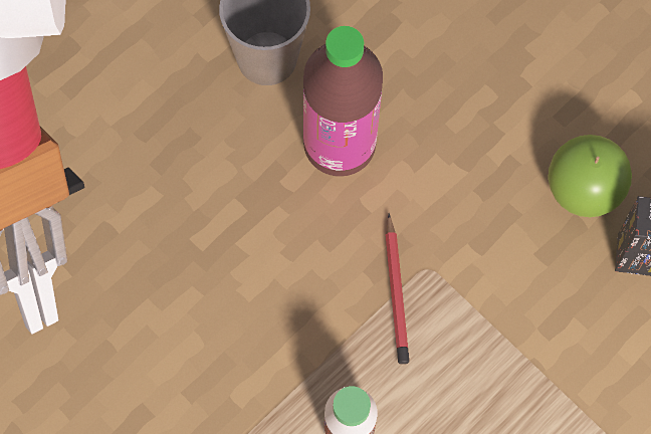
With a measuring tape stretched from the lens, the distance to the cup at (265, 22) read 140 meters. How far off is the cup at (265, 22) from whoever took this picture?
That 140 meters doesn't fit this picture. I'd estimate 1.56 meters.

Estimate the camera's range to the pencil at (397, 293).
1.48 meters

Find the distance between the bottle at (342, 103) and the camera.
1.39 meters

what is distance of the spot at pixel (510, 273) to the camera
1.5 meters

